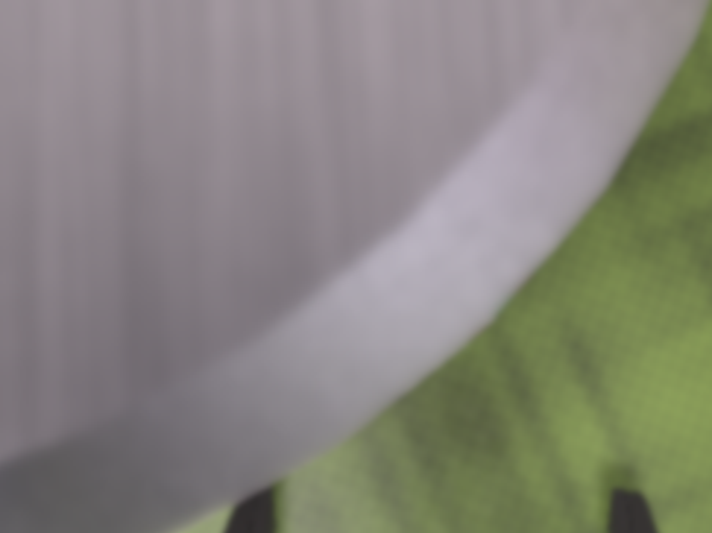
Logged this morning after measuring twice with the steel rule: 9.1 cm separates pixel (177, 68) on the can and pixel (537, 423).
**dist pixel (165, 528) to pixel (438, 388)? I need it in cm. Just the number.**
8.6

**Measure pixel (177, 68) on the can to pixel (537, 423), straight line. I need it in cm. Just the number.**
9.1

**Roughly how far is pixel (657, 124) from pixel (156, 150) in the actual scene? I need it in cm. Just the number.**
9.6

